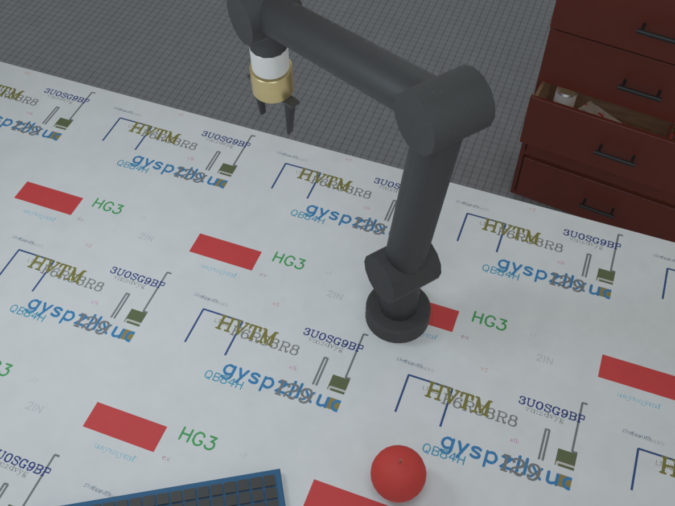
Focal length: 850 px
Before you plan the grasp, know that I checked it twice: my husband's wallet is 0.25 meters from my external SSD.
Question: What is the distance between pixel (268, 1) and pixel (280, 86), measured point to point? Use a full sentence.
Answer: Measured in 3D, the distance from pixel (268, 1) to pixel (280, 86) is 0.18 meters.

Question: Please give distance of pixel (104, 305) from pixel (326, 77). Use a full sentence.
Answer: Measured point to point, pixel (104, 305) and pixel (326, 77) are 1.67 meters apart.

